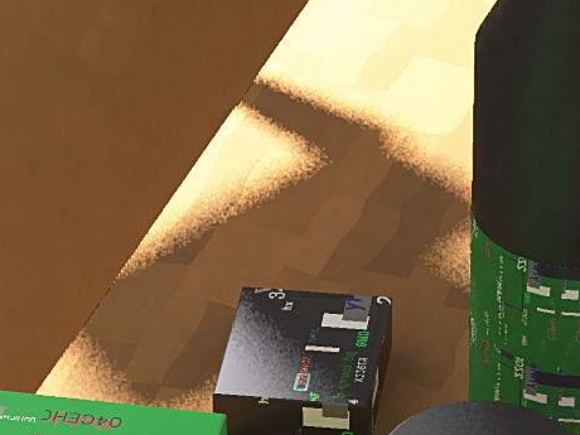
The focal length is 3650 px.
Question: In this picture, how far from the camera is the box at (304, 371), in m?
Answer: Depth: 1.61 m.

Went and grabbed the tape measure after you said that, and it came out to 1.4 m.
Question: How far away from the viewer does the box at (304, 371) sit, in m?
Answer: 1.4 m from the camera.

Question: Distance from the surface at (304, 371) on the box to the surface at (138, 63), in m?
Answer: Straight line: 0.783 m.

